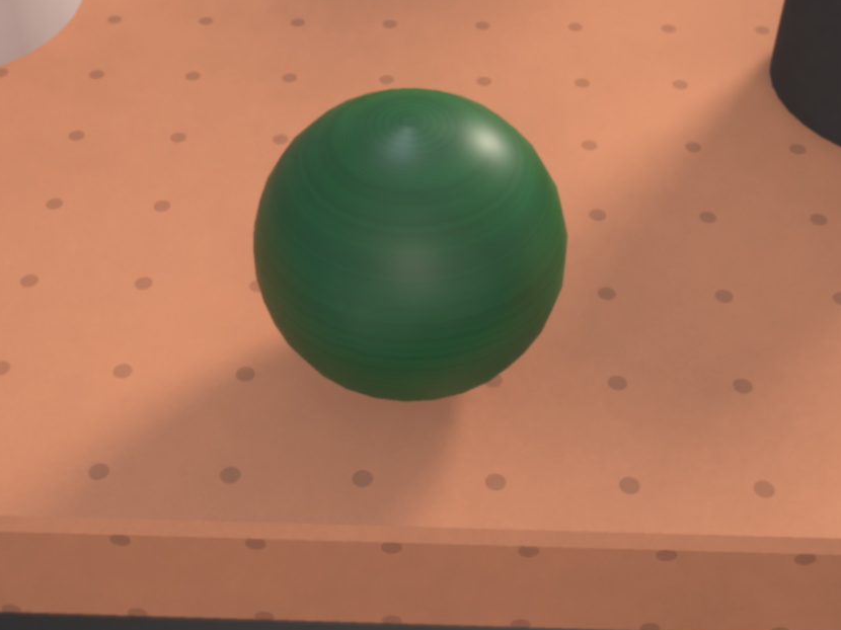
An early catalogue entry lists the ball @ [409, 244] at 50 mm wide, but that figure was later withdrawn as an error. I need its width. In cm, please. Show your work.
Distance from the camera ≈ 23.6 cm
Opposite edges: (253, 245), (566, 245)
Apparent span = 566 - 253 = 313 px
Focal length ≈ 1360 px
True span = distance from the camera × apparent span / focal length = 23.6 × 313 / 1360 = 5.4 cm
